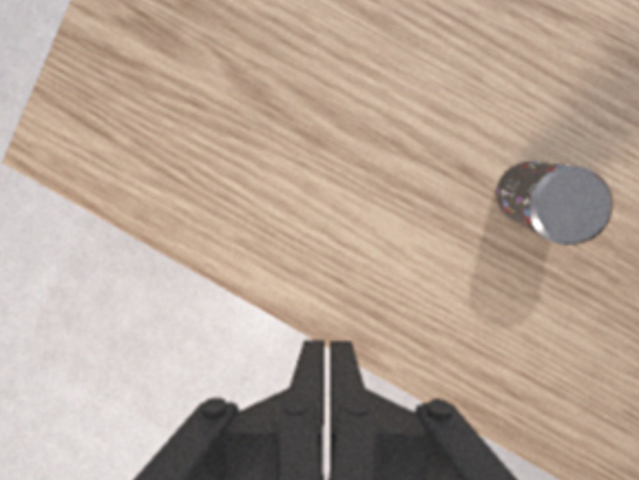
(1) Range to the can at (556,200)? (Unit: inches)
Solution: 15.1 in.
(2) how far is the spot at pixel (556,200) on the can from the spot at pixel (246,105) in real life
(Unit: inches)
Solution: 12.9 in.
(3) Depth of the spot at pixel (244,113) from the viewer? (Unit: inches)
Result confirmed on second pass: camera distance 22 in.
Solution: 22 in.
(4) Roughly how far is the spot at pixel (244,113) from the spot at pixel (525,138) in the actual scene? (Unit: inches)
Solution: 12.8 in.
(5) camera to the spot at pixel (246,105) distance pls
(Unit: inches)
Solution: 21.9 in.
